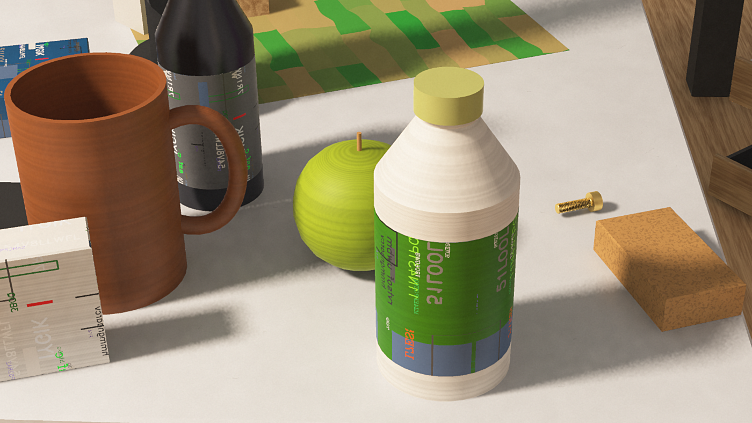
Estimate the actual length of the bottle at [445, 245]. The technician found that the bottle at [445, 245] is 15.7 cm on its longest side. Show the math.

Real size = 15.7 cm (from the question)
Answer: 15.7 cm
